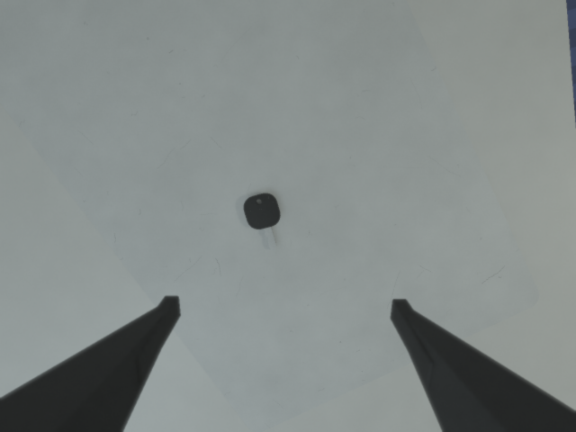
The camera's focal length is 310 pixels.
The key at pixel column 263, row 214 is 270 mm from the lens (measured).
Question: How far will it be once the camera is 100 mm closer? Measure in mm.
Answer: 170 mm

